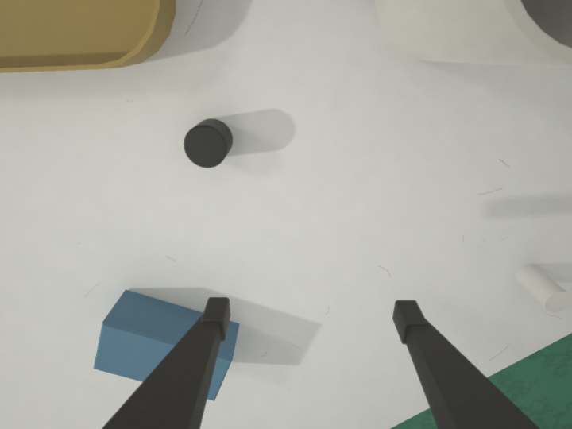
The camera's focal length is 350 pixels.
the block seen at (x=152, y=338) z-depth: 225 mm
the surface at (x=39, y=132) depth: 207 mm
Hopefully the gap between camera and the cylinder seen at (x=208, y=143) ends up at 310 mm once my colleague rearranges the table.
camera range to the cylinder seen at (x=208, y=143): 186 mm
